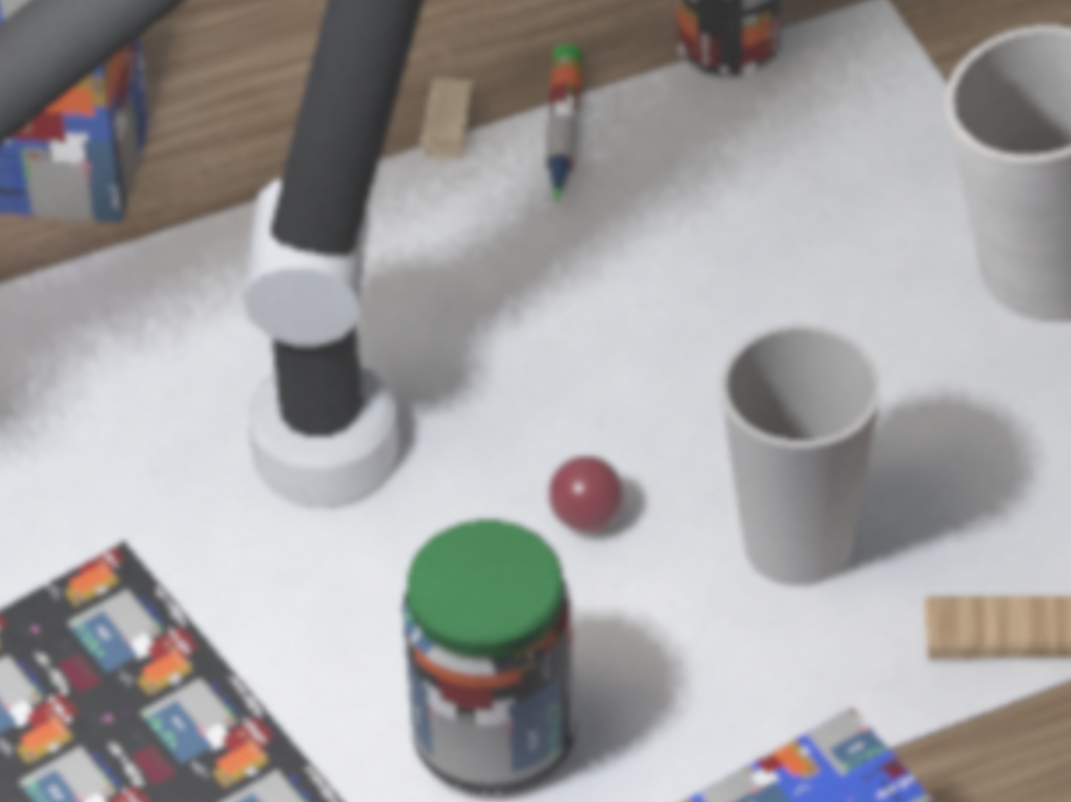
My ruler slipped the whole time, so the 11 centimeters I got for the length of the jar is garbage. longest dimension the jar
12 centimeters
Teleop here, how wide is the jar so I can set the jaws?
7 centimeters
